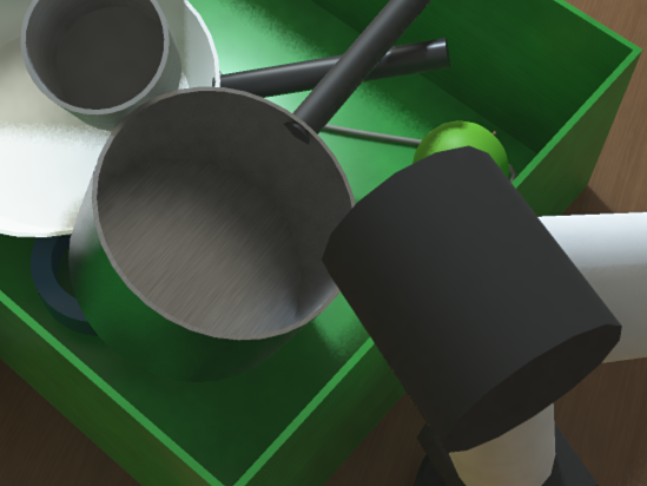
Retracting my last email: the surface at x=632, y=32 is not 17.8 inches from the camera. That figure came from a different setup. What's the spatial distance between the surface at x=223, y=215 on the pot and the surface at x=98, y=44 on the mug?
It comes to 5.7 inches.
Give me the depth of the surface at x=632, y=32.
Around 39.3 inches.
